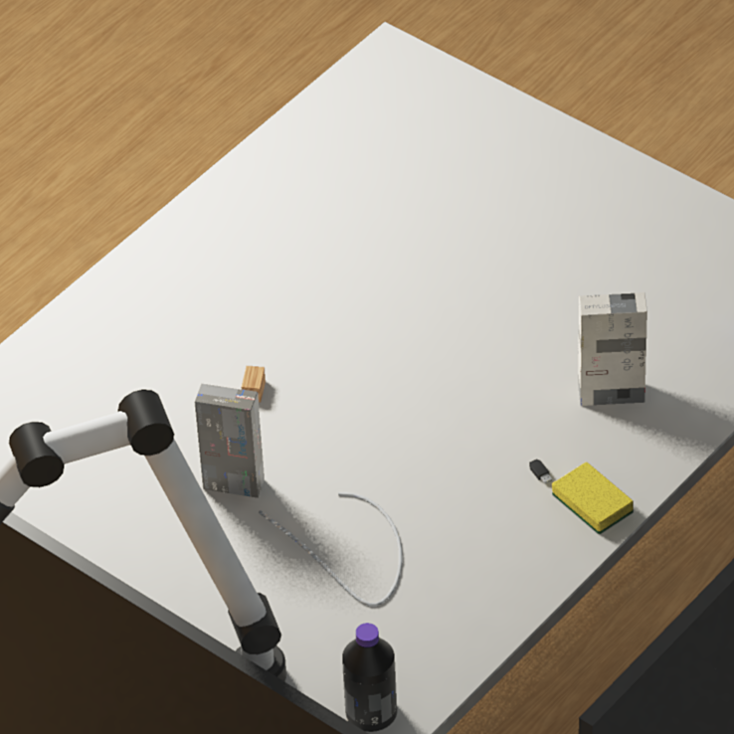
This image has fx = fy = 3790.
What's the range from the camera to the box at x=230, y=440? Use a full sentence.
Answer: The z-distance from the camera to the box at x=230, y=440 is 5.19m.
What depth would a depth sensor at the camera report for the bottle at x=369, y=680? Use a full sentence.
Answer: The range from the camera to the bottle at x=369, y=680 is 4.89m.
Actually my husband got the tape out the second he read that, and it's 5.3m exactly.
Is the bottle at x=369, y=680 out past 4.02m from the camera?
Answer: yes
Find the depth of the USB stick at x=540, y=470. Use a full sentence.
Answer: The z-distance from the camera to the USB stick at x=540, y=470 is 5.7m.
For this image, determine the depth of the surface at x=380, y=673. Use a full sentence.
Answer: Relative to the camera, the surface at x=380, y=673 sits at a depth of 5.3m.
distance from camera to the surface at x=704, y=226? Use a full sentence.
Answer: The camera is separated from the surface at x=704, y=226 by 6.07m.
